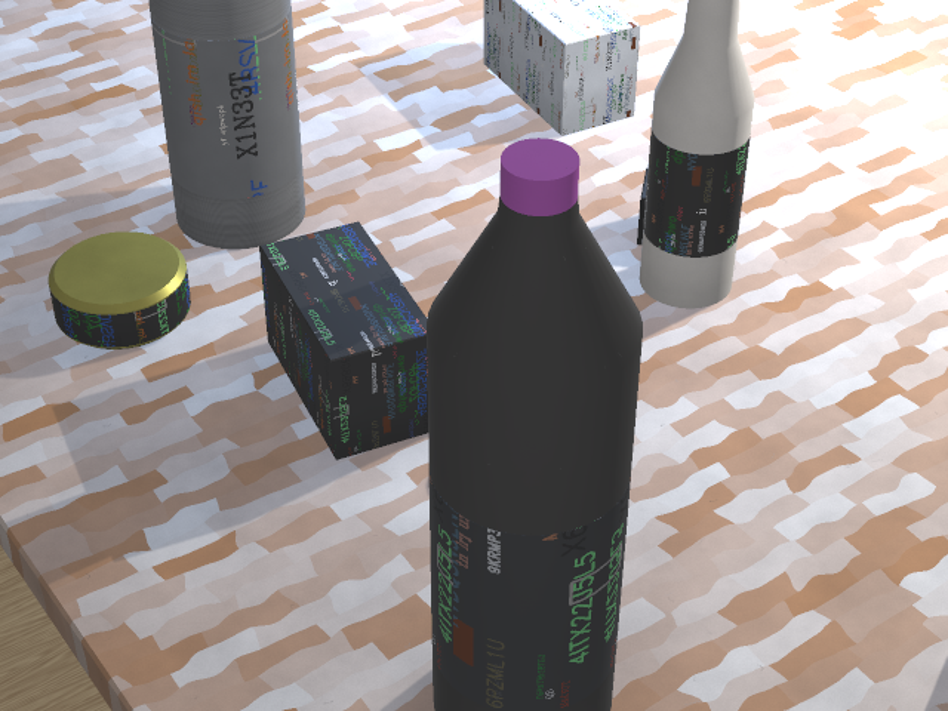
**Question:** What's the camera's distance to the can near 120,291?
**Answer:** The camera is 1.036 m from the can near 120,291.

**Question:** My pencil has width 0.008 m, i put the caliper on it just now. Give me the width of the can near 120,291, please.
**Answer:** Close to 0.082 m.

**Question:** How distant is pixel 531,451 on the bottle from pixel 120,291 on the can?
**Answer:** Somewhere around 0.438 m.

